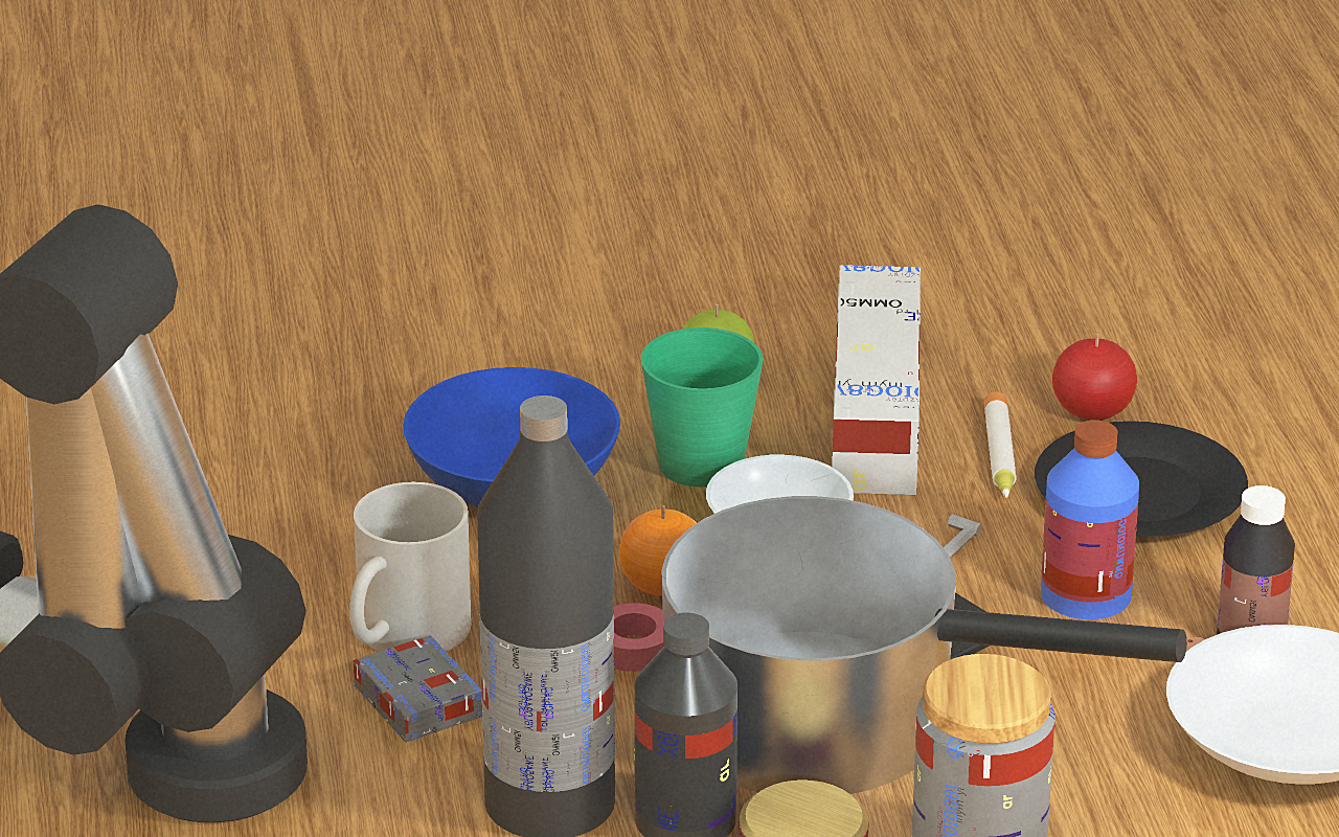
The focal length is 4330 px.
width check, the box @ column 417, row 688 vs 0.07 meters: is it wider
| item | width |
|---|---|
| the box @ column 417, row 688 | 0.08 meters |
yes
